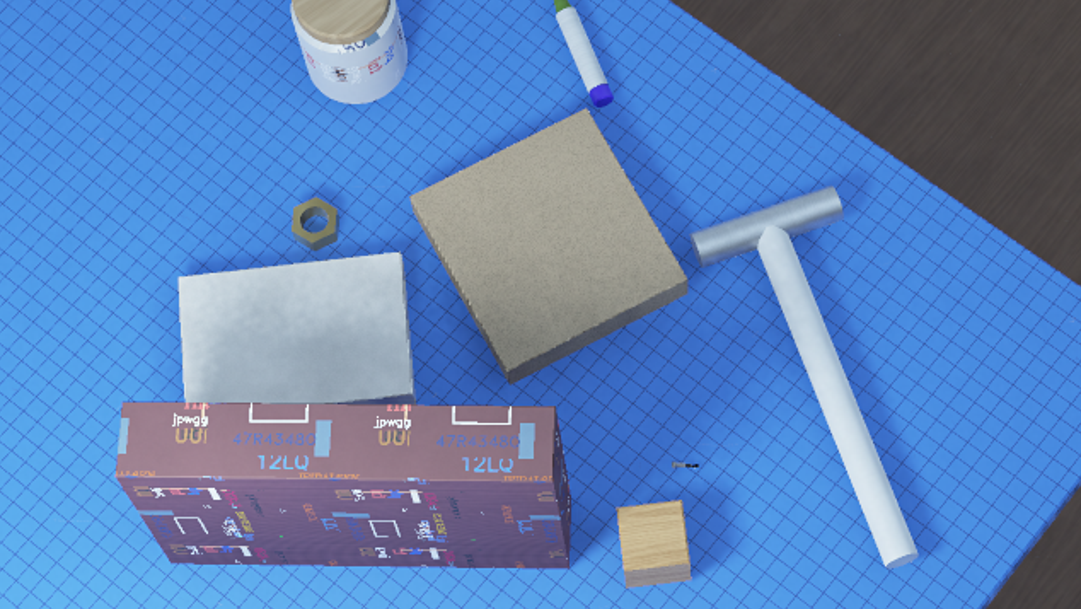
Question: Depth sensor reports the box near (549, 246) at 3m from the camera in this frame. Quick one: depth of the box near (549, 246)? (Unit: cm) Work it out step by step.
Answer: Distance from the camera = 300.0 cm, as given
Answer: 300.0 cm
